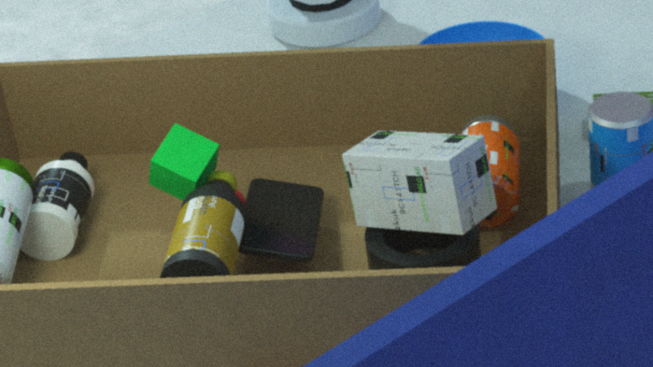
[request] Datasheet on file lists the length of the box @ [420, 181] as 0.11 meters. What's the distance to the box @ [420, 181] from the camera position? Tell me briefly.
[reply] The box @ [420, 181] is at a depth of 1.26 meters.
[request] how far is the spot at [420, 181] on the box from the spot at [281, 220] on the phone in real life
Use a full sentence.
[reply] The direct distance between the spot at [281, 220] on the phone and the spot at [420, 181] on the box works out to 0.14 meters.
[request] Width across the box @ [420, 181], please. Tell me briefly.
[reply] Measured across, the box @ [420, 181] comes to 0.07 meters.
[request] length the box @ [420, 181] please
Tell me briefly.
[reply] Along its longest axis, the box @ [420, 181] measures 0.11 meters.
